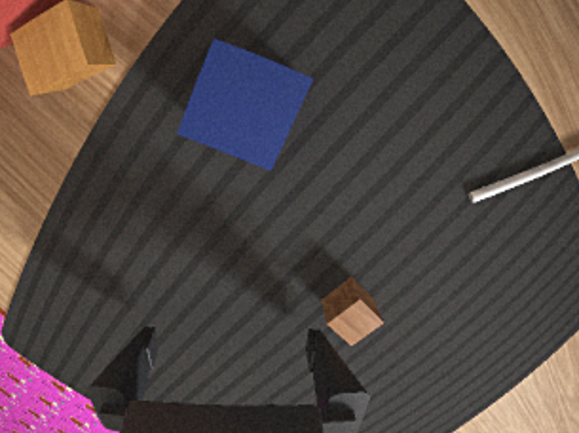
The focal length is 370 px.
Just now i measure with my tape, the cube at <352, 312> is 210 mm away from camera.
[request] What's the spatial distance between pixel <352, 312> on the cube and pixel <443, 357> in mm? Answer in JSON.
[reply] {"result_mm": 120}
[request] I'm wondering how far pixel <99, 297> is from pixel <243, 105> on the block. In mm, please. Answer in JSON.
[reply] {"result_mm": 172}
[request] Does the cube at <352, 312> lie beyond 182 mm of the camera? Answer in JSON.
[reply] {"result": true}
